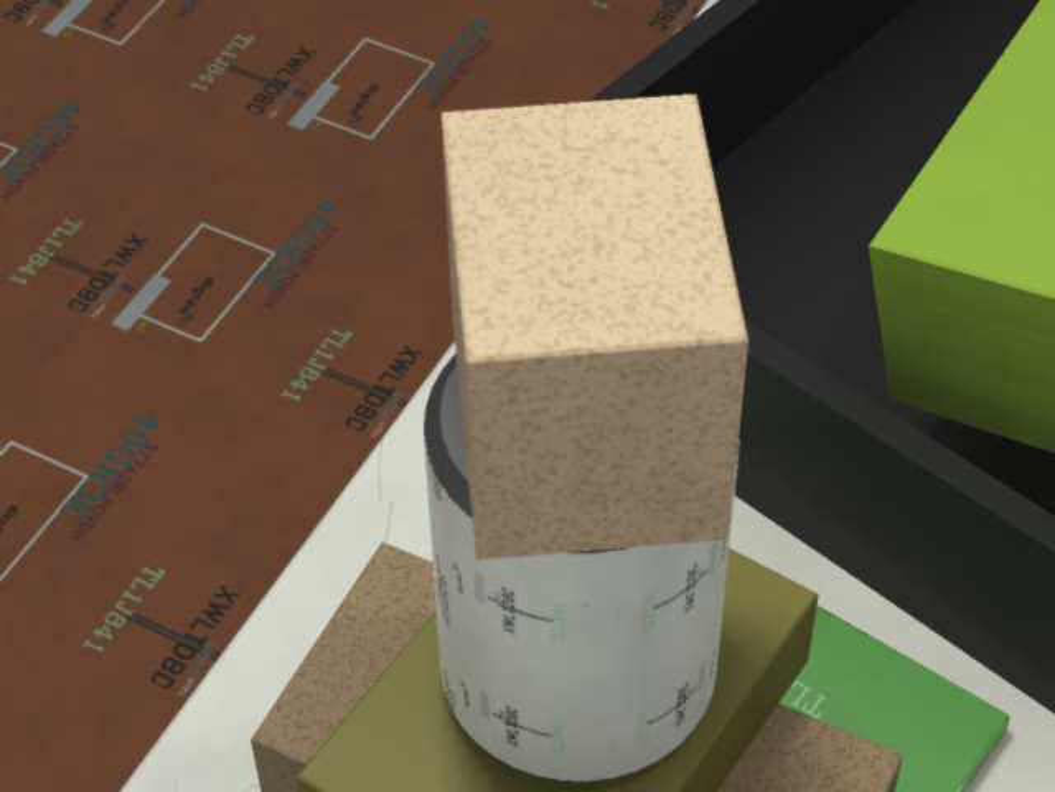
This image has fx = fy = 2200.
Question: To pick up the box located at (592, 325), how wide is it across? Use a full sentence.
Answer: The width of the box located at (592, 325) is 5.8 centimetres.

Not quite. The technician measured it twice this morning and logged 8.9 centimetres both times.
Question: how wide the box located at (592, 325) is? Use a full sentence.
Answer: The true width of the box located at (592, 325) is 8.9 centimetres.

